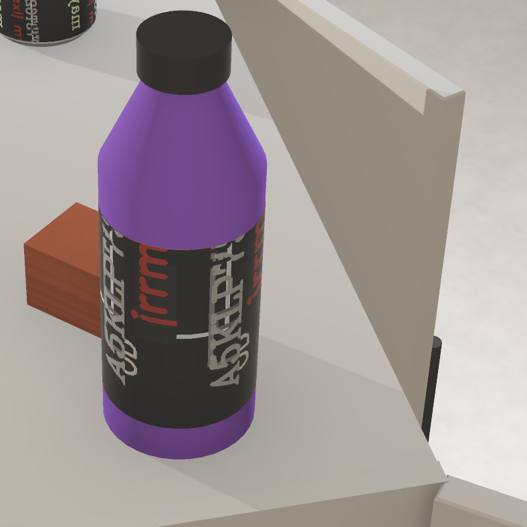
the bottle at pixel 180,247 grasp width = 5.5 cm
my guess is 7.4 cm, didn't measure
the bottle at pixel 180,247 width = 5.5 cm
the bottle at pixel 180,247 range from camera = 55 cm
